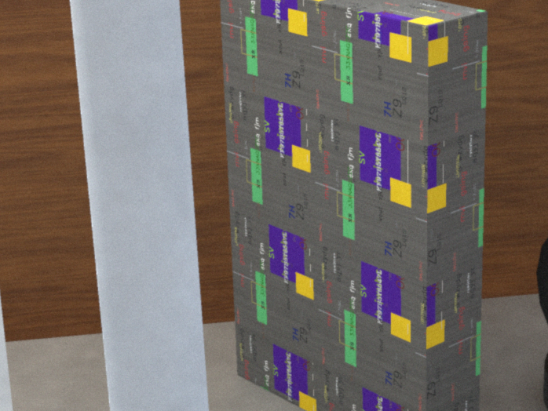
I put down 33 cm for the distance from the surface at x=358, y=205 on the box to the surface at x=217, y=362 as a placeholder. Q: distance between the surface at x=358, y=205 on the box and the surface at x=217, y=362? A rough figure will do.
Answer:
roughly 24 cm
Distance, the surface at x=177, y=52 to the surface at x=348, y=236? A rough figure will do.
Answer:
roughly 42 cm
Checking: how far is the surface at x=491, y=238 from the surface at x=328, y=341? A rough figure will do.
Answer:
roughly 33 cm
